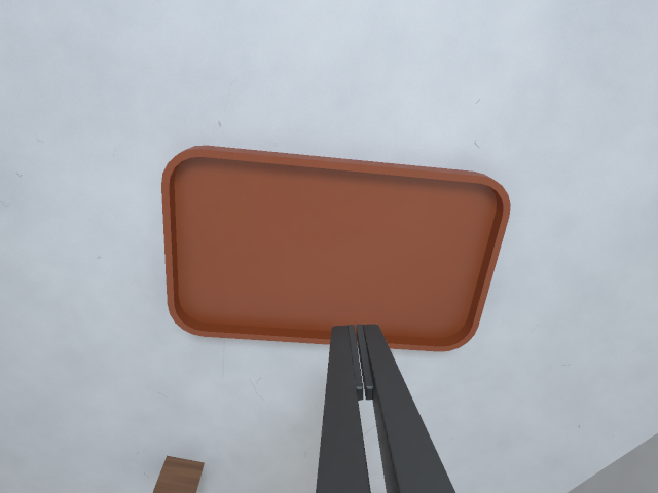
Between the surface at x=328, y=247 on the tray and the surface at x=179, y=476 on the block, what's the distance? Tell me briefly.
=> ~19.7 centimetres
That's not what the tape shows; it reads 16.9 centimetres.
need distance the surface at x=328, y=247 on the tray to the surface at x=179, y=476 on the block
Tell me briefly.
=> From what you told me, 16.9 centimetres.
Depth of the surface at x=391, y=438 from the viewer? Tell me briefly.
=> Depth: 8.2 centimetres.
